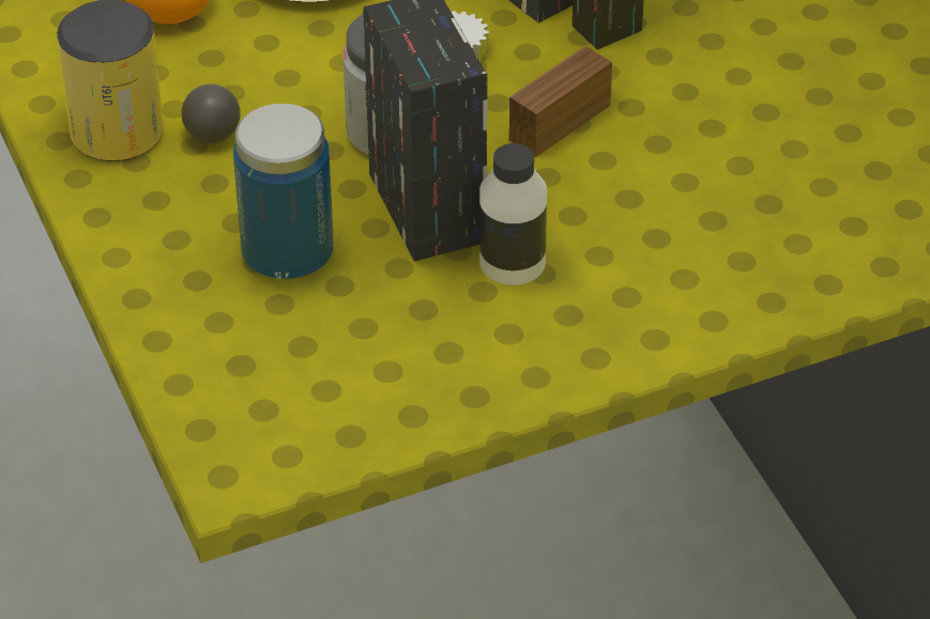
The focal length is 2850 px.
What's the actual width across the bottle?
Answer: Just about 5 cm.
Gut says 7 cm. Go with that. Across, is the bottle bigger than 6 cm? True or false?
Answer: false
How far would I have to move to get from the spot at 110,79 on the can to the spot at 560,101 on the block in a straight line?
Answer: Straight line: 35 cm.
